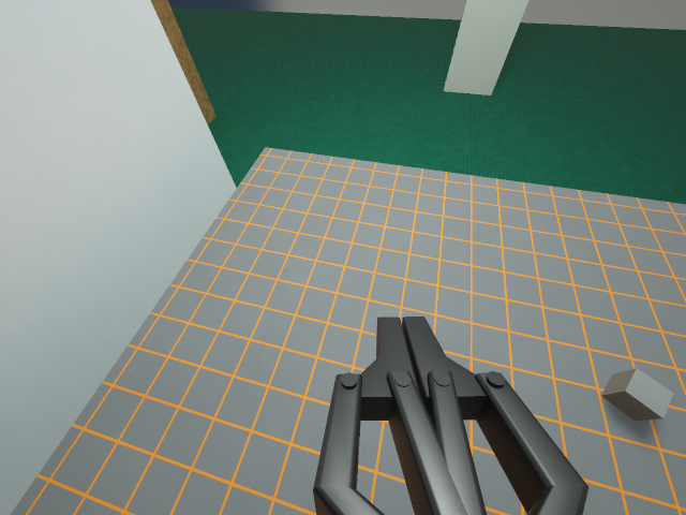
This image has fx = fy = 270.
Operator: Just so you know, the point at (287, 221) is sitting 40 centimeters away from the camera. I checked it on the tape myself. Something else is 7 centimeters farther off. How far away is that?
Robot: 47 centimeters
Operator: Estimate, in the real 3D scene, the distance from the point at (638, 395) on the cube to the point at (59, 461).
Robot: around 51.6 centimeters
